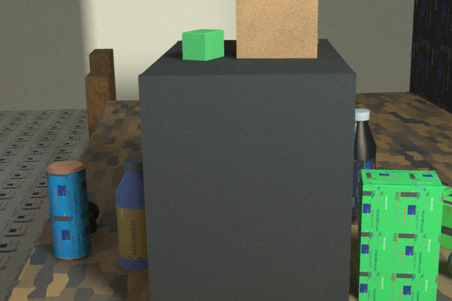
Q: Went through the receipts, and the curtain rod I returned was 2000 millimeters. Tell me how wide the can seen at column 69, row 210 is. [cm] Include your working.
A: Depth: about 94.4 cm
Endpoints: (50, 212), (88, 209)
Span in pixels = sqrt((88 - 50)^2 + (212 - 209)^2) = 38 px
Focal length: about 680 px
Physical span = depth * span in pixels / focal length = 94.4 * 38 / 680 = 5.3 cm
